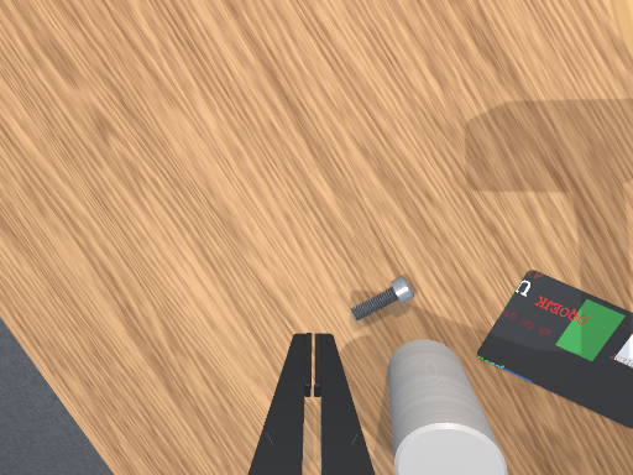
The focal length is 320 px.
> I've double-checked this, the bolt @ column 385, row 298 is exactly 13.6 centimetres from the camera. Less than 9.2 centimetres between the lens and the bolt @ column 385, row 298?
No.
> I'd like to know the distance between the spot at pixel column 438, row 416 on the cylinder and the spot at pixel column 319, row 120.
11.4 centimetres.
